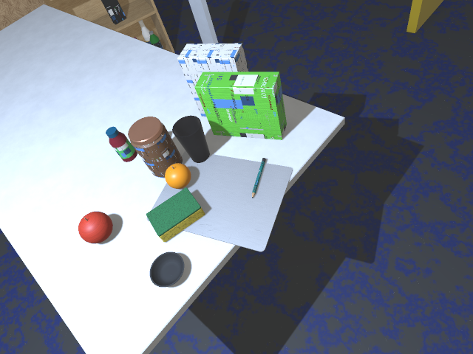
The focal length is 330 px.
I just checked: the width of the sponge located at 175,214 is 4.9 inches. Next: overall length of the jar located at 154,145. approximately 5.9 inches
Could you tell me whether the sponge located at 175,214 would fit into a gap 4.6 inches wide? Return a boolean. false
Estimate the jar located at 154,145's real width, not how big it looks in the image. approximately 3.7 inches
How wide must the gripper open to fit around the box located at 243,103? approximately 8.9 inches
